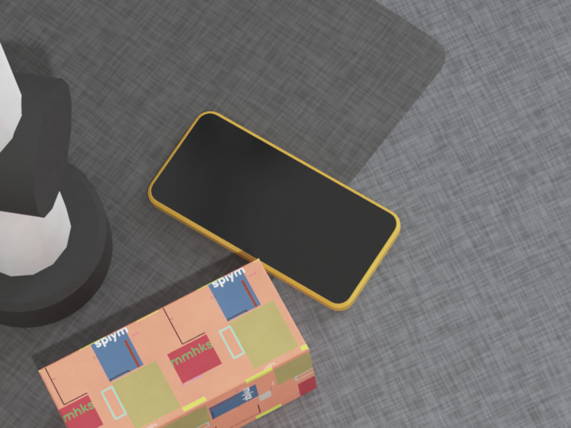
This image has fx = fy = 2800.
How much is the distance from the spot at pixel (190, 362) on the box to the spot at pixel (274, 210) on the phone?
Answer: 14 centimeters
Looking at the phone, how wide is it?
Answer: 7 centimeters
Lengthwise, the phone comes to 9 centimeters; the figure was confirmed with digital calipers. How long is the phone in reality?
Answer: 9 centimeters
